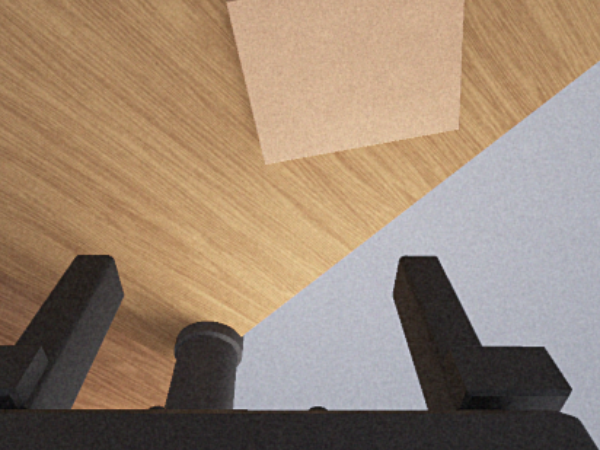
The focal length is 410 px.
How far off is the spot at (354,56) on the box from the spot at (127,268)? 34.5 cm
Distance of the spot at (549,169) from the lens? 127.9 cm
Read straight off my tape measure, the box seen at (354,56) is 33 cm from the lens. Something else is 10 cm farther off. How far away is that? 43 cm
